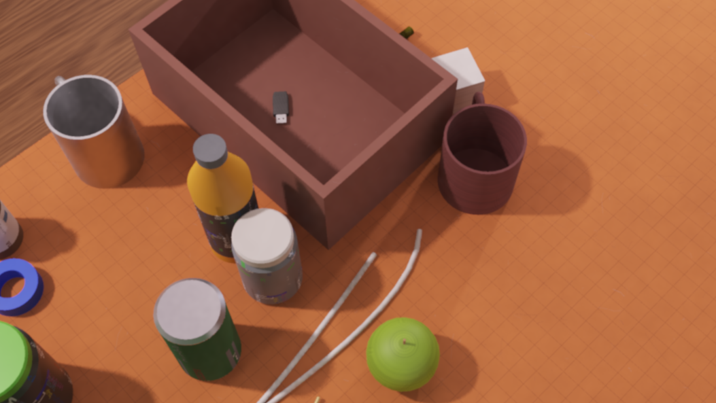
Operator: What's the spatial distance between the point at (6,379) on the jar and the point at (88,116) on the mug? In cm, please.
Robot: 34.8
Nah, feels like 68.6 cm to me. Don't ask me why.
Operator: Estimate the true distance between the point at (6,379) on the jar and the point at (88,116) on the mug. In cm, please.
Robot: 34.8
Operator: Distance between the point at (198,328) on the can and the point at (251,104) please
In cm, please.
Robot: 34.8
